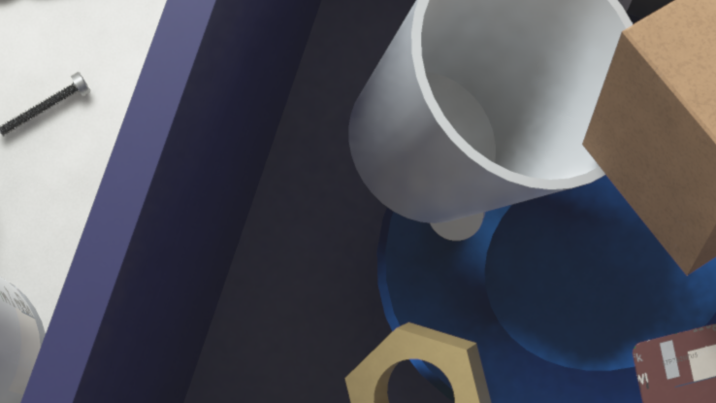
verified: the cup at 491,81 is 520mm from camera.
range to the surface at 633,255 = 522mm
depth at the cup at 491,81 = 520mm
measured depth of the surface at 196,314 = 544mm
